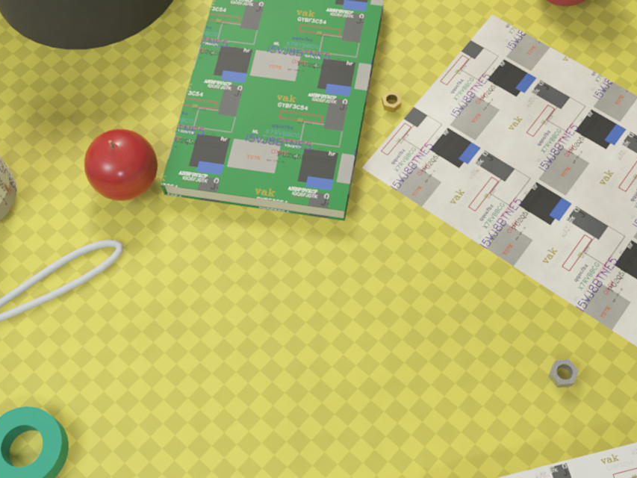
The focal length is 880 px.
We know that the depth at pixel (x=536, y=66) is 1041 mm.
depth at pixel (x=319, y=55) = 1028 mm
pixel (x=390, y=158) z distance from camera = 995 mm
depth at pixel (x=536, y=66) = 1041 mm
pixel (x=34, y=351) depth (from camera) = 913 mm
